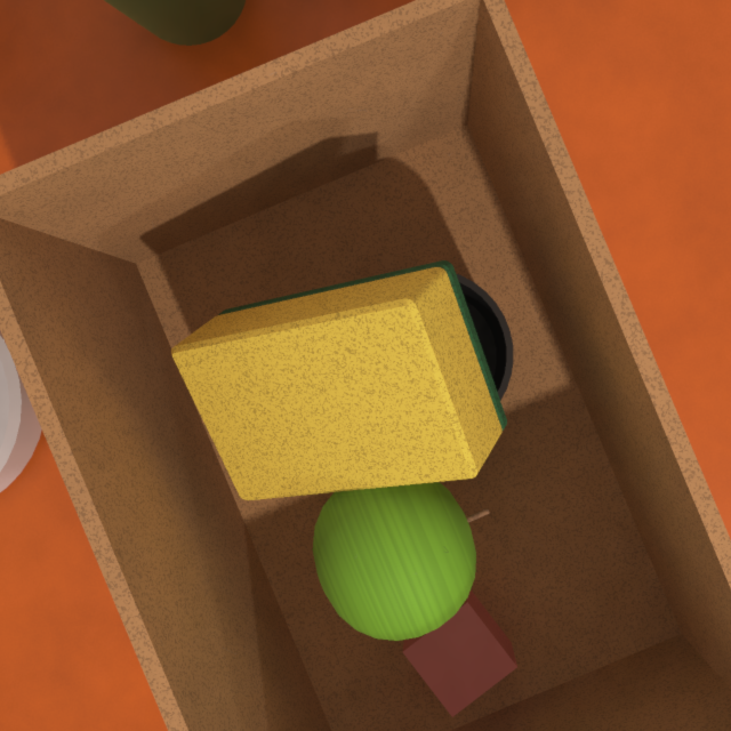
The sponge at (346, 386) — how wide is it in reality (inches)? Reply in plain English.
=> The width of the sponge at (346, 386) is 3.1 inches.
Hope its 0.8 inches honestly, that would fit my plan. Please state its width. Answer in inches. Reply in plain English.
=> The true width of the sponge at (346, 386) is 3.1 inches.
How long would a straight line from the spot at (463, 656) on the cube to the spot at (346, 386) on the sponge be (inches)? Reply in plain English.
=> In the real scene, the spot at (463, 656) on the cube and the spot at (346, 386) on the sponge are separated by 6.6 inches, point to point.
